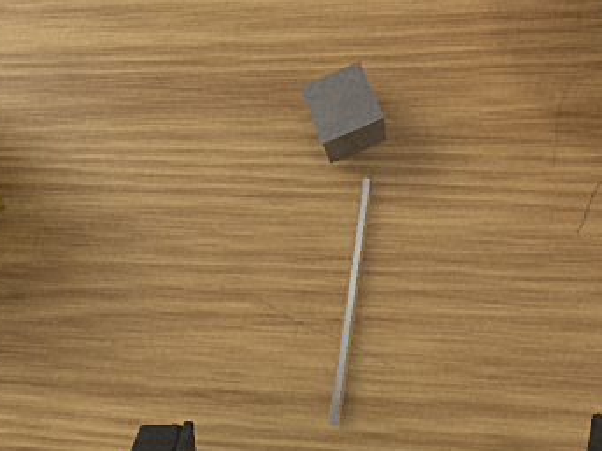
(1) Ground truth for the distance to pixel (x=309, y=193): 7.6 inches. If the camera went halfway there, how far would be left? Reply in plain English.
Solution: Going by the figure you gave, it's 3.8 inches.
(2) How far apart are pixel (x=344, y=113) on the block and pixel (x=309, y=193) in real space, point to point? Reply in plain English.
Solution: I get 1.2 inches.
